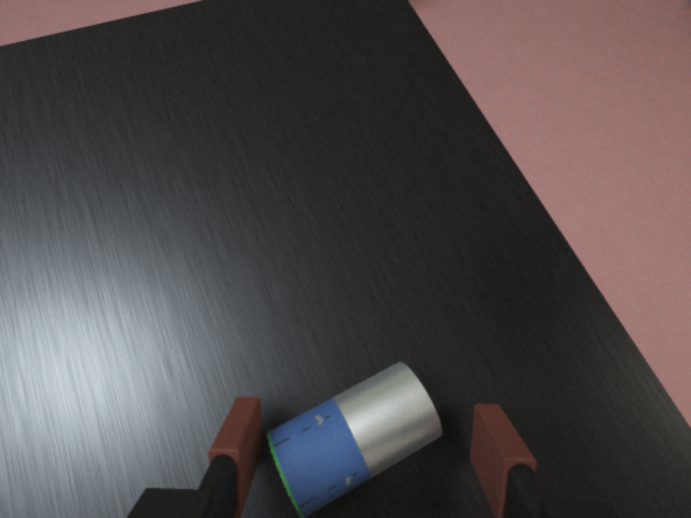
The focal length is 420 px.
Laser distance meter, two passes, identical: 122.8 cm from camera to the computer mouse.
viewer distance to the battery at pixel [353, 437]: 15.1 cm
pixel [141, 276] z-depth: 20 cm
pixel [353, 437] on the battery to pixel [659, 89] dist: 190.5 cm
